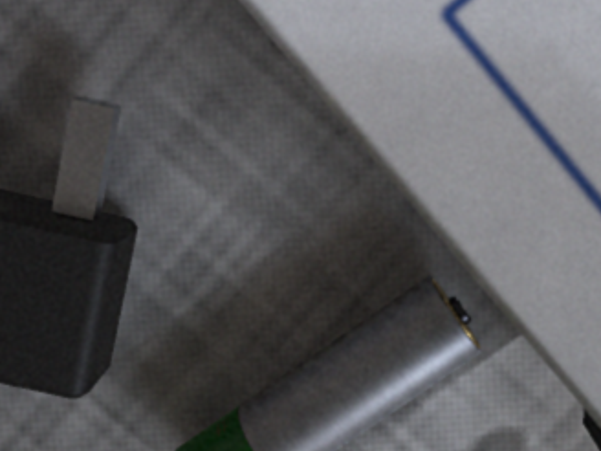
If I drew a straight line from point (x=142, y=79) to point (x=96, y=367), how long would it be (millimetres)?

45 mm

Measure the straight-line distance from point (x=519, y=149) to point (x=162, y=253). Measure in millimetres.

81 mm

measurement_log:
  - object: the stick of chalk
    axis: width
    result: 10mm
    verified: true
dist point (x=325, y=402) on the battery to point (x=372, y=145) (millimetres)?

65 mm

